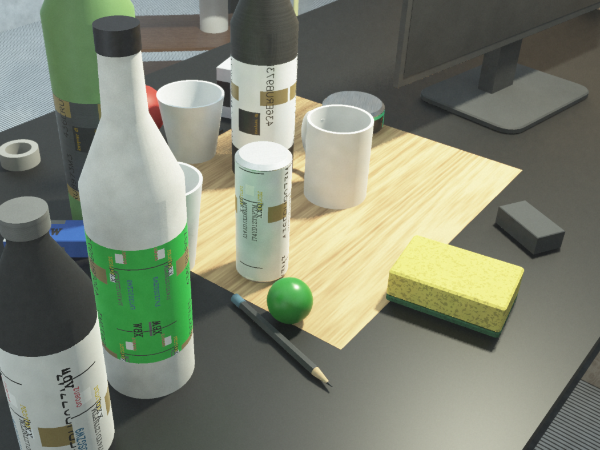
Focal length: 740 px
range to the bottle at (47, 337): 0.45m
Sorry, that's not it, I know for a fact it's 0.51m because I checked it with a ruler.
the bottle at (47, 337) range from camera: 0.51m
